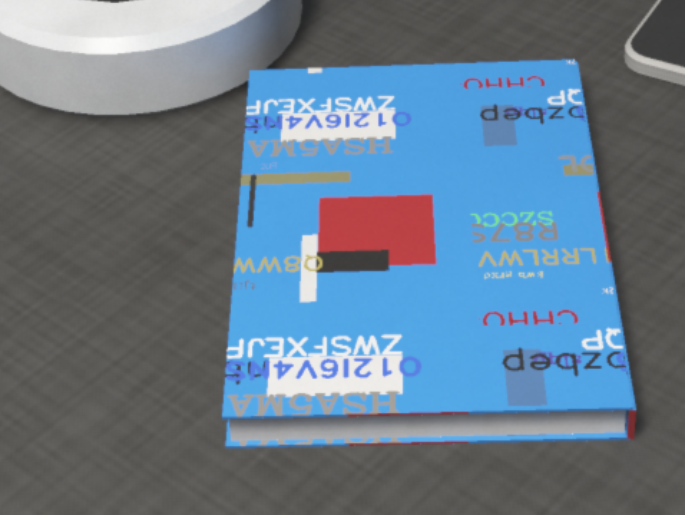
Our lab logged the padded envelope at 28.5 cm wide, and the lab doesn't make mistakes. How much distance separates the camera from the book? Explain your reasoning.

Real span ≈ 11.8 cm
Edges: (236, 257), (608, 249)
Span in pixels = √((608 - 236)² + (257 - 249)²) = 372 px
Focal length ≈ 1800 px
Depth = focal length × real span / span in pixels = 1800 × 11.8 / 372 = 57.1 cm
